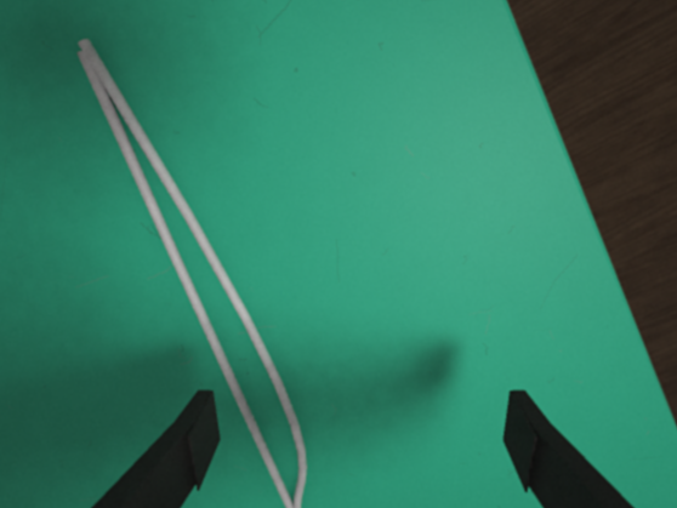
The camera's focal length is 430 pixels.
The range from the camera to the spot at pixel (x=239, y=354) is 20 cm.
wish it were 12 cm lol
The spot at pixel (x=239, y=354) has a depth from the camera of 20 cm.
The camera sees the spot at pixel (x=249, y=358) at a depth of 20 cm.
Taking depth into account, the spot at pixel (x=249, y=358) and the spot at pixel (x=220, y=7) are 14 cm apart.
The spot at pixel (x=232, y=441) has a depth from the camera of 22 cm.
